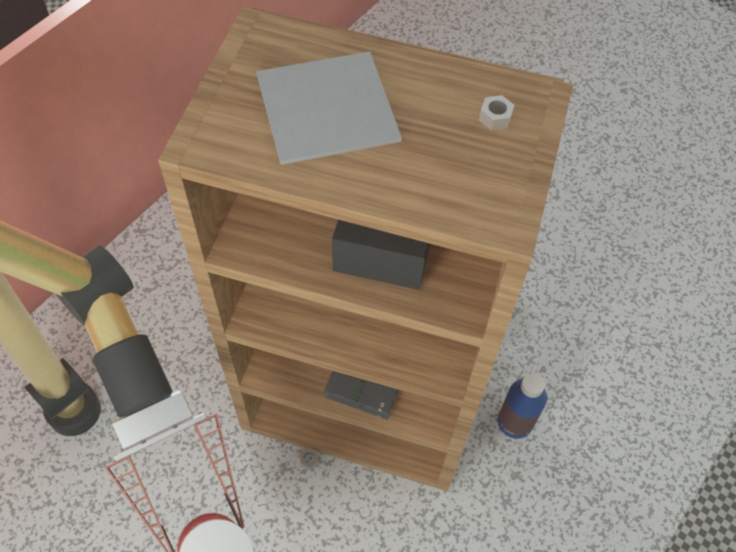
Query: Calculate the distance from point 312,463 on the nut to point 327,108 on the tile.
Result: 0.631 meters
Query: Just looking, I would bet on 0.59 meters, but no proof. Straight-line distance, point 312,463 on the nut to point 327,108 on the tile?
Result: 0.631 meters
